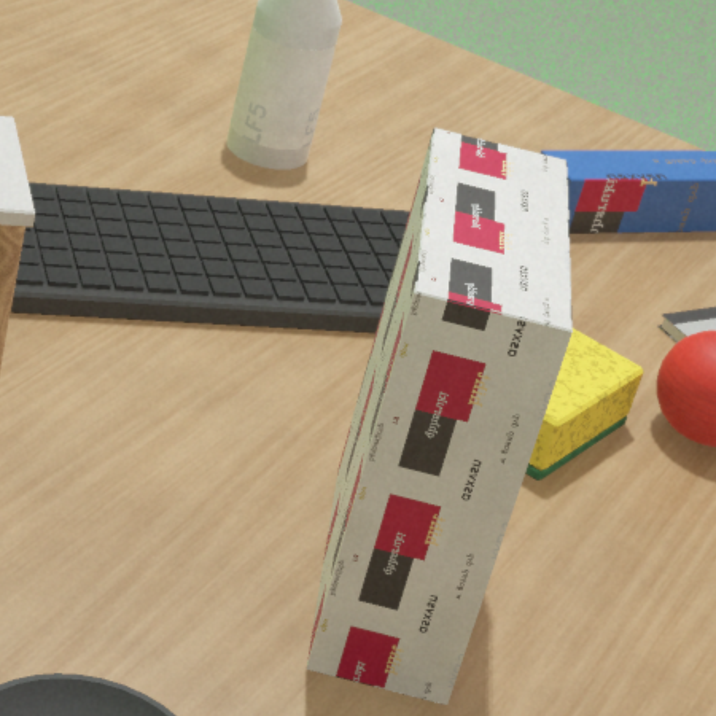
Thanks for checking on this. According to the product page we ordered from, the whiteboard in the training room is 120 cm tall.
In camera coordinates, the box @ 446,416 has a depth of 80 cm.
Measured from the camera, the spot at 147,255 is 112 cm away.
